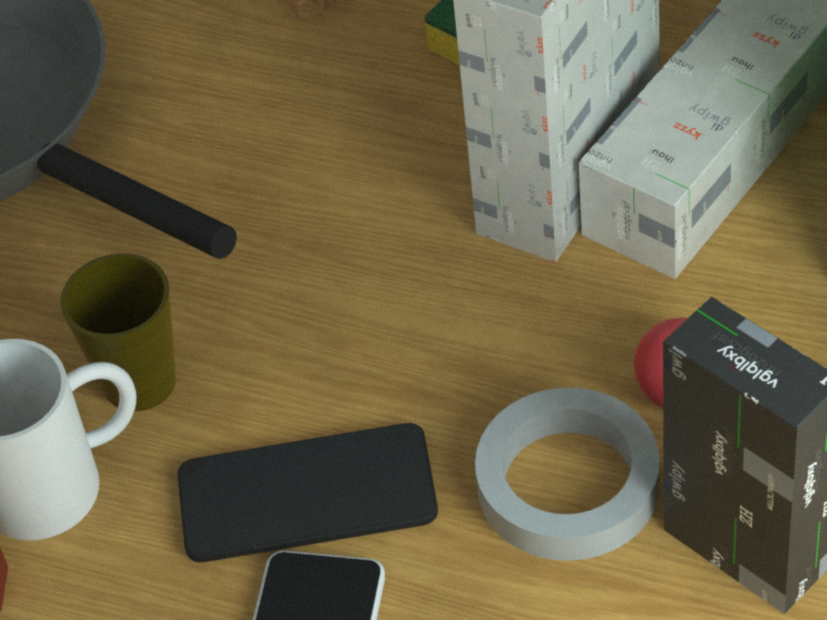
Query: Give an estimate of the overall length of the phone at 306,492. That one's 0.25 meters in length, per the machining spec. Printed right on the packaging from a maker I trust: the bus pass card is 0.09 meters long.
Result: The true length of the phone at 306,492, not its pixel size, is 0.25 meters.
